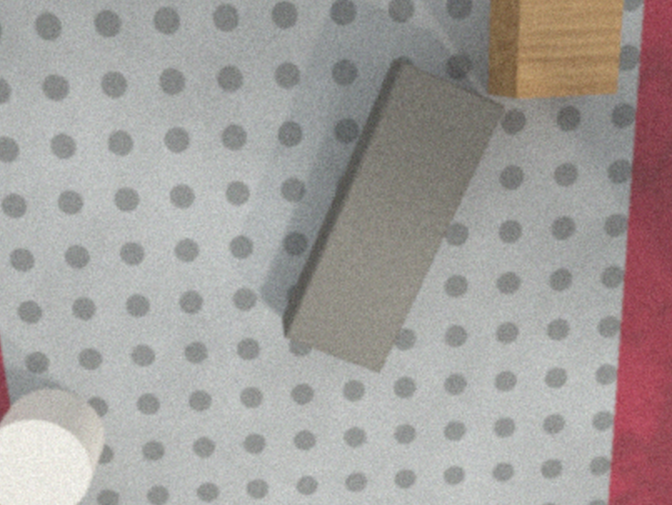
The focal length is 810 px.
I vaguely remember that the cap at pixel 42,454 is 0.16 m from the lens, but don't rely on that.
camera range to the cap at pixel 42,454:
0.29 m
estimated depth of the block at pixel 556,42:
0.27 m
